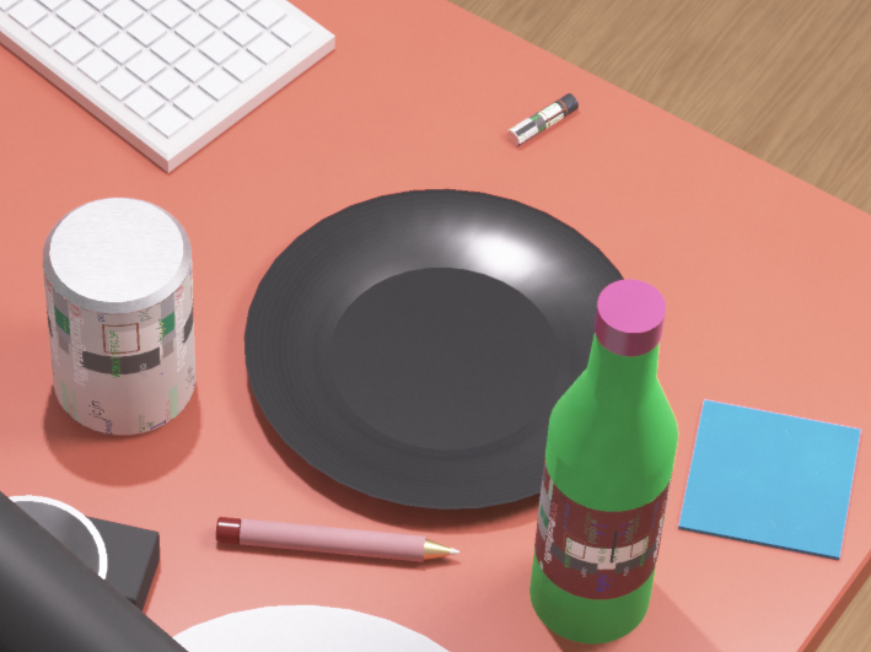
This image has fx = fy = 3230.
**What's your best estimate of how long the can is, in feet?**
~0.4 ft

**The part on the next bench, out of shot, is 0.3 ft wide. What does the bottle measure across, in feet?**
~0.2 ft

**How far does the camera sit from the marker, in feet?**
~5.3 ft

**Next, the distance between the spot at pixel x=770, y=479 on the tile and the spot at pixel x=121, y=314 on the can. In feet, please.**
~1.1 ft

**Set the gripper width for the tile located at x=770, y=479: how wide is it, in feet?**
~0.3 ft

